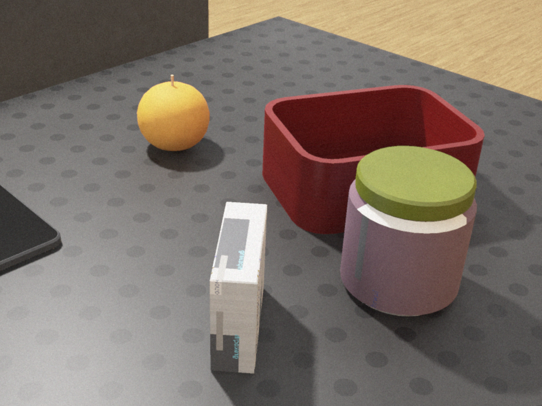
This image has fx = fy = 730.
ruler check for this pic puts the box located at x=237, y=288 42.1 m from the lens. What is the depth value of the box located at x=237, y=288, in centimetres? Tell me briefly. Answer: 42.1 m can't be right. It looks like about 42.1 centimetres.
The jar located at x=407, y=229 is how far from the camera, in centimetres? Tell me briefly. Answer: It's about 46.6 centimetres away.
